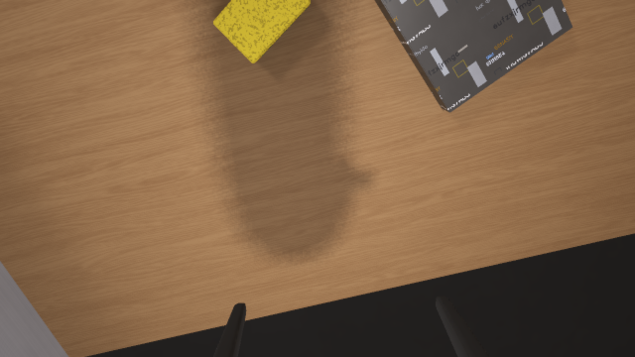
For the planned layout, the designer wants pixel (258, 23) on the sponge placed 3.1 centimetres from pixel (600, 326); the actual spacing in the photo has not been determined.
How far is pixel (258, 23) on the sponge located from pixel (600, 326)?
~221.6 centimetres
